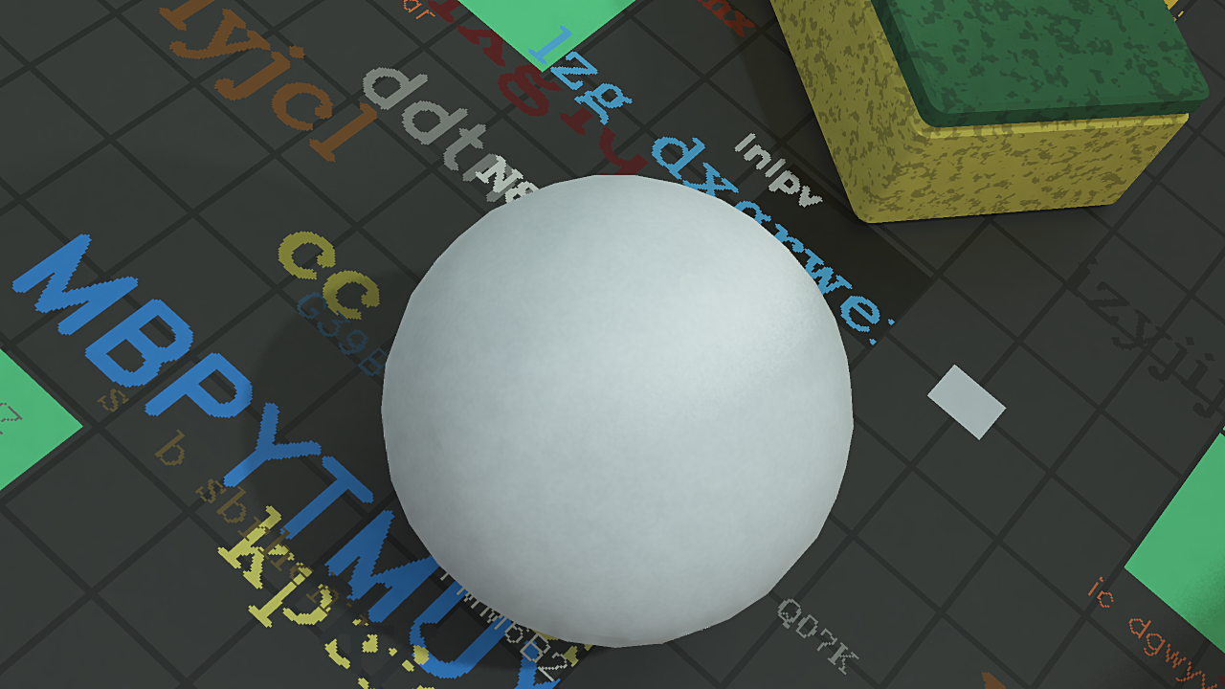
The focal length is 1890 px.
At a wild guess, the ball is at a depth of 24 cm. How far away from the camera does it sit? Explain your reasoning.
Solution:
Actual size ~ 6.4 cm
Edges: (441, 255), (792, 565)
Size in the image = sqrt((792 - 441)**2 + (565 - 255)**2) = 468 px
Distance = focal length * actual size / size in the image = 1890 * 6.4 / 468 = 25.8 cm
